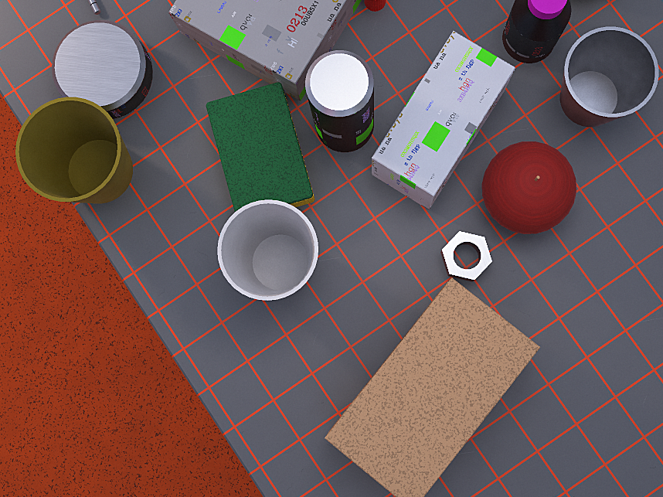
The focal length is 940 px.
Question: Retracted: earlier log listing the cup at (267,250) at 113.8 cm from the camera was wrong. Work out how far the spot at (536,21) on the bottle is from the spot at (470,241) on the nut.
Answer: Around 19.2 cm.

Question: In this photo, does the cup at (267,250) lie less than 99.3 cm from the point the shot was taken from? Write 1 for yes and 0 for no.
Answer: 1

